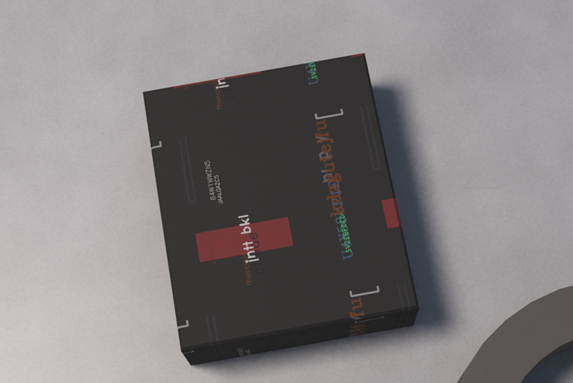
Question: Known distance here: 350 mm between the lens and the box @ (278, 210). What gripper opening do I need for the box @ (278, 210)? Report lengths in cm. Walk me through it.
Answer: Depth = 35.0 cm (as stated)
Edge pixels: (163, 229), (393, 188)
Size in pixels = √((393 - 163)² + (229 - 188)²) = 234 px
Focal length ≈ 1180 px
Real size = depth · size in pixels / focal length = 35.0 · 234 / 1180 = 6.9 cm
